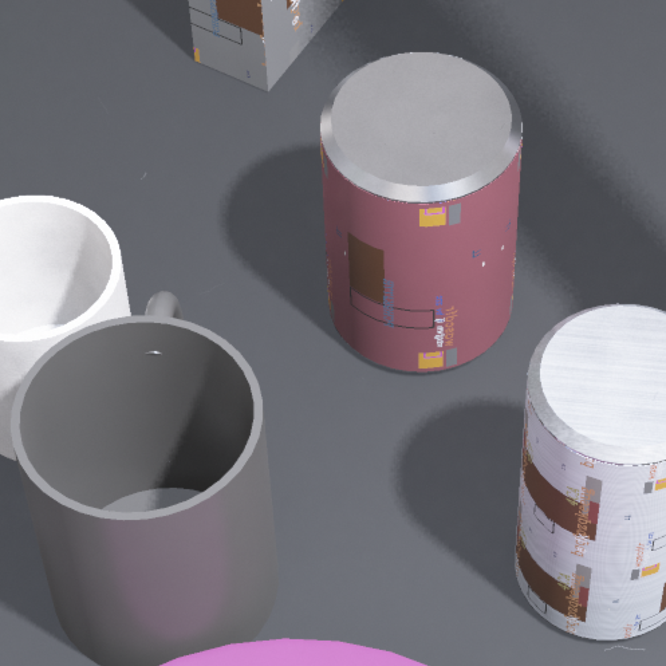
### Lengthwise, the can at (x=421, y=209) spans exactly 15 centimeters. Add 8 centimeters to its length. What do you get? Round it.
23 centimeters.

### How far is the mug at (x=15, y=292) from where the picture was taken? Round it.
107 centimeters.

